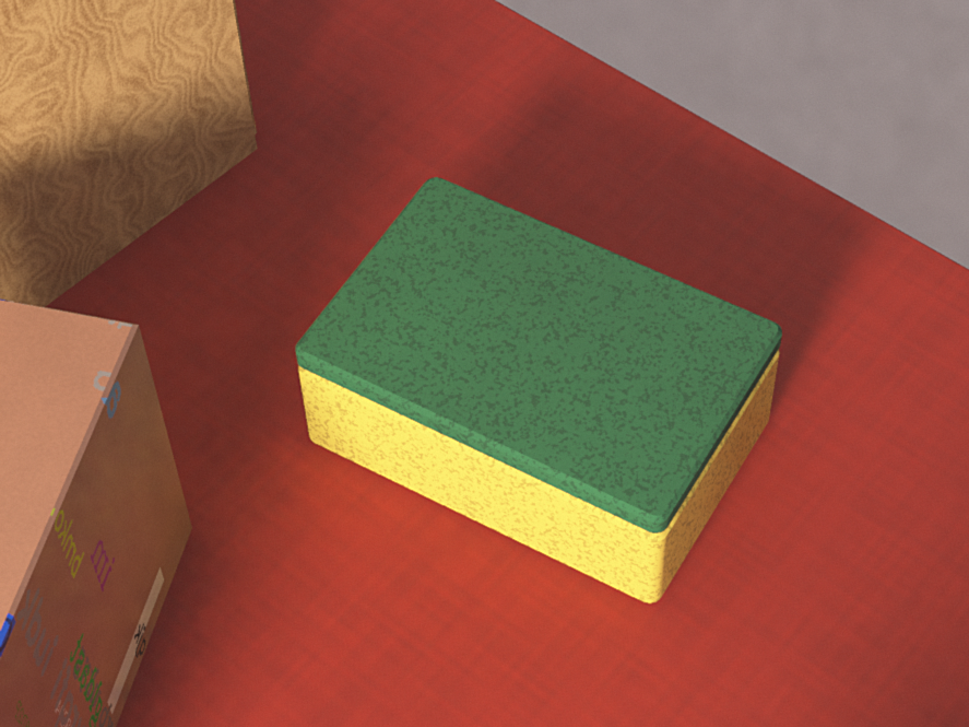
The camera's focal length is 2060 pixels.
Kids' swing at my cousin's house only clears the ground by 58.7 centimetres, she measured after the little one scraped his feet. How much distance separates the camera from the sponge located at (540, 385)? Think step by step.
Actual span: about 9.3 cm
Opposite edges: (343, 285), (735, 474)
Span in the image = sqrt((735 - 343)^2 + (474 - 285)^2) = 435 px
Depth = focal length * actual span / span in the image = 2060 * 9.3 / 435 = 44.0 cm
